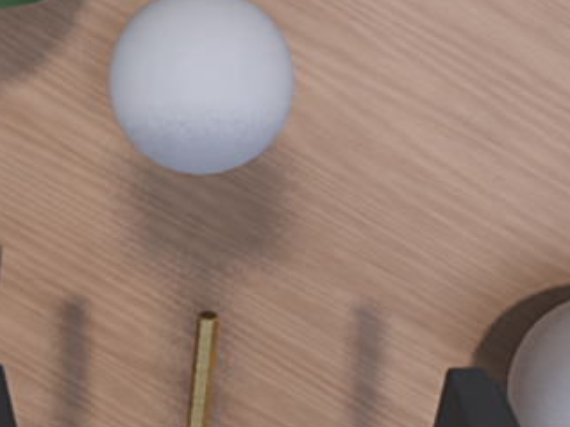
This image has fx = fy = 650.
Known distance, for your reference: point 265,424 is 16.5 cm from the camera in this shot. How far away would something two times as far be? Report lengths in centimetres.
33 cm
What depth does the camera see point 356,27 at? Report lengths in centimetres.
roughly 13.3 cm
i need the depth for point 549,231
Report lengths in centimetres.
roughly 14.7 cm
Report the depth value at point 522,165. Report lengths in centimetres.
roughly 14.2 cm
